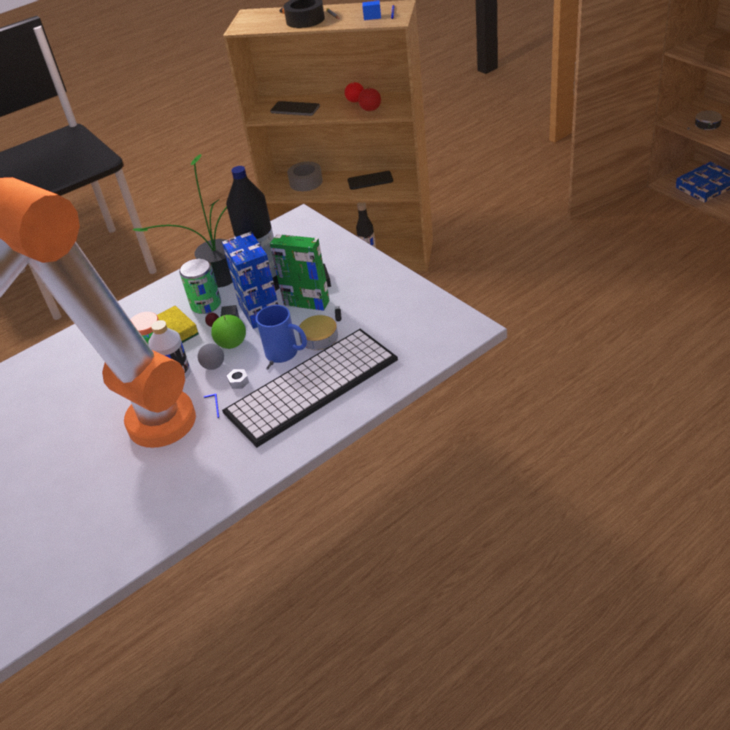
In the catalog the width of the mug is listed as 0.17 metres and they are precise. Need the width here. 0.17 metres
